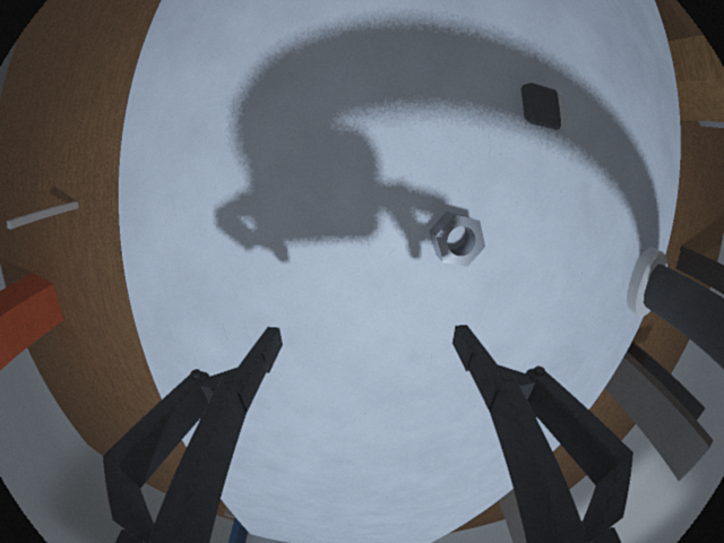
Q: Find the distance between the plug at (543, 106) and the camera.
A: around 12.9 cm
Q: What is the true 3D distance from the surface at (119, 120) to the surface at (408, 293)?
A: around 135.7 cm
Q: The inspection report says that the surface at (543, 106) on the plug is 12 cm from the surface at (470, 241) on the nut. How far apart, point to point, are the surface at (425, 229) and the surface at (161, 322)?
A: around 25.2 cm
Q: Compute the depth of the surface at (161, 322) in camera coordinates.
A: around 19.4 cm
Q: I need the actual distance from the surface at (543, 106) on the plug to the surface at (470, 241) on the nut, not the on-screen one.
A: 12 cm
